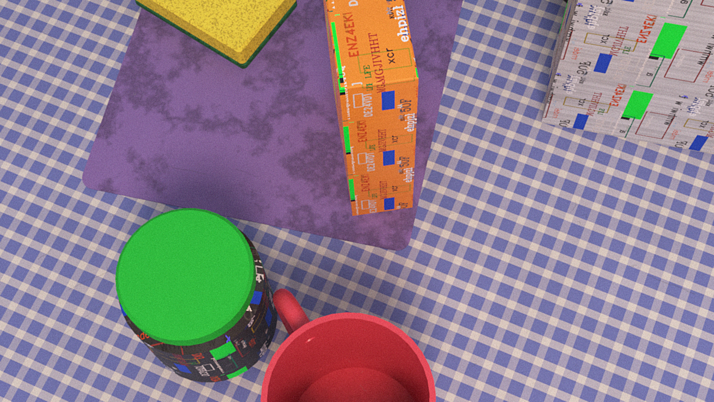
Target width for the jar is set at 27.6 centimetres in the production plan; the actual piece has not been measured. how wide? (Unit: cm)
about 7.8 centimetres

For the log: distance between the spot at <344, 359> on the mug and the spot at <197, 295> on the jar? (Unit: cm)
about 10.4 centimetres

